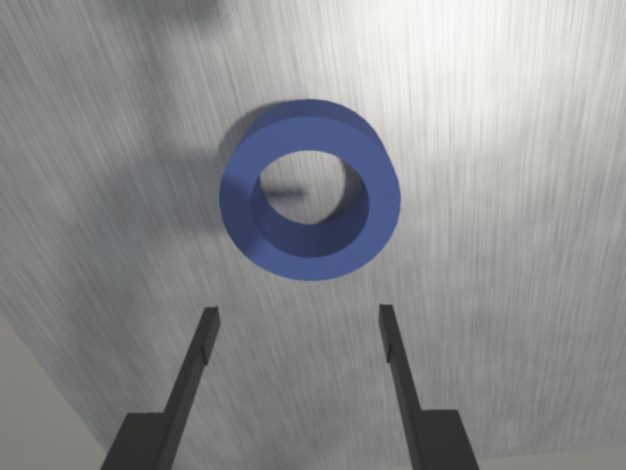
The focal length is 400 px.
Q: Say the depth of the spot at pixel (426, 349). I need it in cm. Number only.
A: 38
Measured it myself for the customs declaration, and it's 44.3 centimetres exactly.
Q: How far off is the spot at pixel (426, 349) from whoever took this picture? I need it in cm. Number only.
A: 44.3
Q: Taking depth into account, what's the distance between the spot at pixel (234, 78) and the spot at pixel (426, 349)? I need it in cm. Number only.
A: 34.1
